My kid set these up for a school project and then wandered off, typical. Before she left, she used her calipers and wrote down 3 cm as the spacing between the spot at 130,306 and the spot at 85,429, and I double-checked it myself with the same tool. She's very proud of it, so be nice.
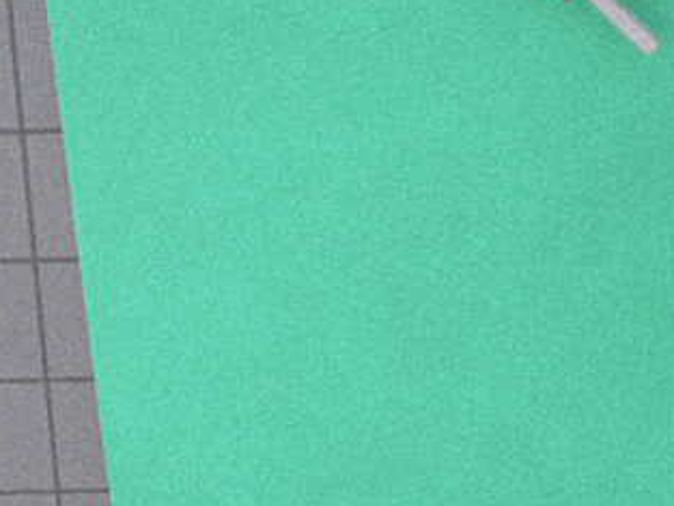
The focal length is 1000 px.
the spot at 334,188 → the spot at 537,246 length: 4 cm
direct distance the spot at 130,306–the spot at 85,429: 3 cm
